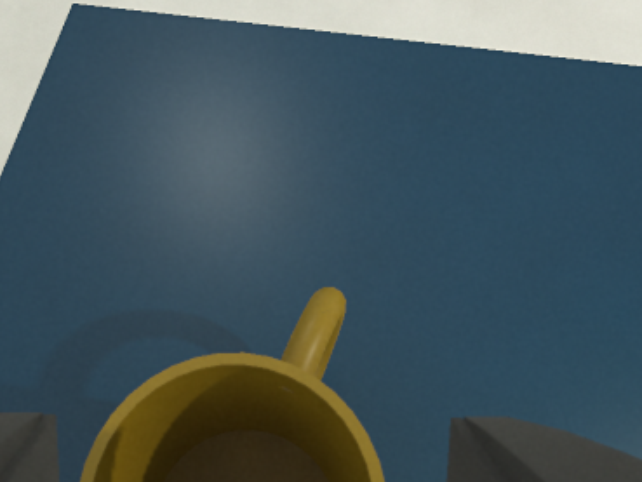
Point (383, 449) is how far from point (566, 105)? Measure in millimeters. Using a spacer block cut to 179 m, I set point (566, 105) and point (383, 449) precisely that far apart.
I think there's been a mix-up: it looks like 179 millimetres, not 179 m.
